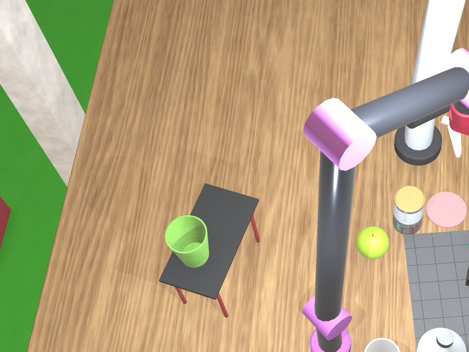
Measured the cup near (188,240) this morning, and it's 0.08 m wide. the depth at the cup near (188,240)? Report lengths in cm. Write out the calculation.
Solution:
Real size = 8.0 cm (as stated)
Opposite edges: (173, 220), (208, 258)
Size in pixels = sqrt((208 - 173)^2 + (258 - 220)^2) = 52 px
Focal length: about 820 px
Distance from the camera = focal length * real size / size in pixels = 820 * 8.0 / 52 = 126.2 cm
